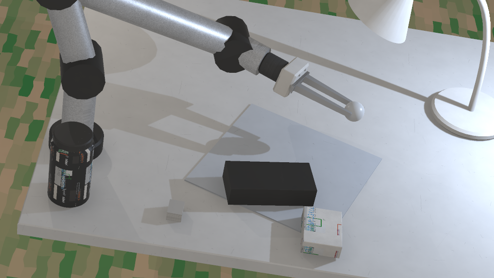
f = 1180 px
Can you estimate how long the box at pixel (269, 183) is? The longest visible dimension of the box at pixel (269, 183) is 0.16 m.
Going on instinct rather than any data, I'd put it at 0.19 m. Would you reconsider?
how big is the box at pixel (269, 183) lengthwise Along its longest axis, the box at pixel (269, 183) measures 0.16 m.
